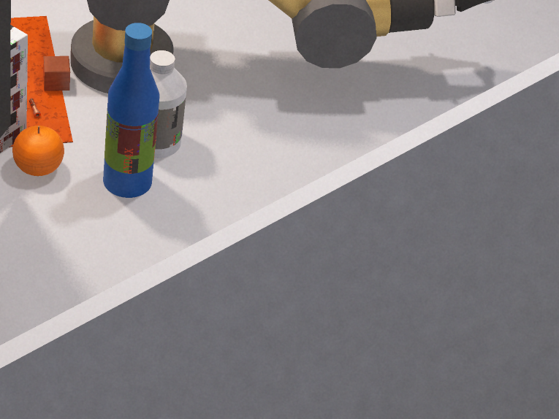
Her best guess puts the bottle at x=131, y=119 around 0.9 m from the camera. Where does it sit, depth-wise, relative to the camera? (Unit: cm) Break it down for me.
Actual size ≈ 5.8 cm
Edge pixels: (107, 108), (158, 112)
Size in the image = √((158 − 107)² + (112 − 108)²) = 51 px
Focal length ≈ 1400 px
Distance from the camera = focal length × actual size ÷ size in the image = 1400 × 5.8 ÷ 51 = 159.2 cm
